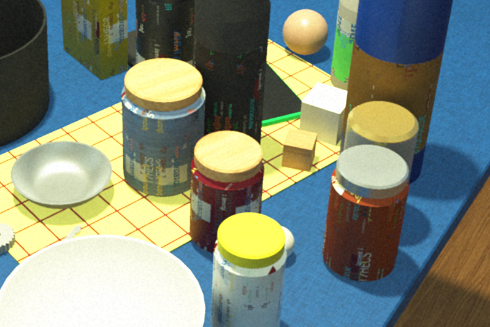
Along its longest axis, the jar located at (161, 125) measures 0.142 metres.
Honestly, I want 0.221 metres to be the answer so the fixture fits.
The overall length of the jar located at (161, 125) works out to 0.142 metres.
